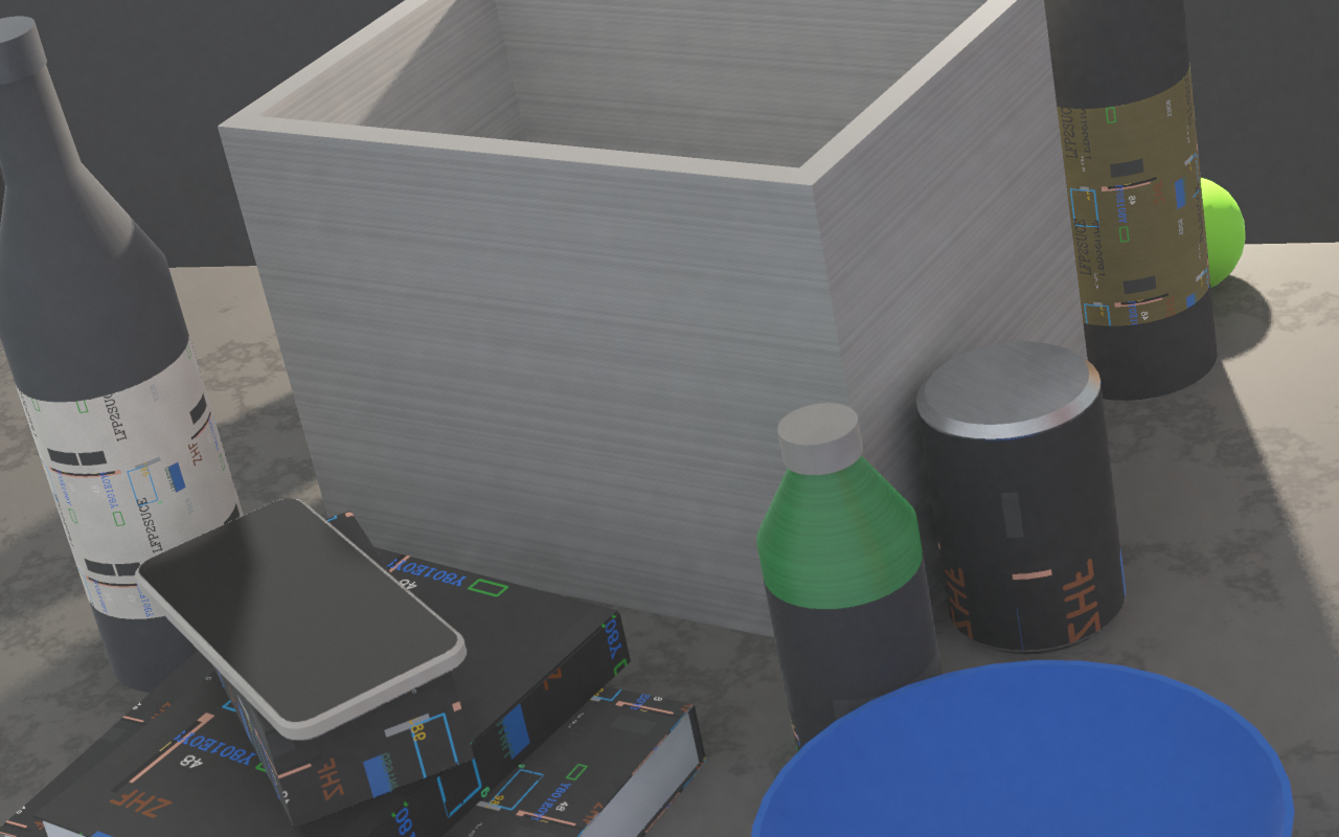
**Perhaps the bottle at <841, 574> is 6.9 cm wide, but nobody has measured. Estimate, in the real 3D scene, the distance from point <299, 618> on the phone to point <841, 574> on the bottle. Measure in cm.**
About 20.8 cm.

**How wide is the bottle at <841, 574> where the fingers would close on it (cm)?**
About 6 cm.

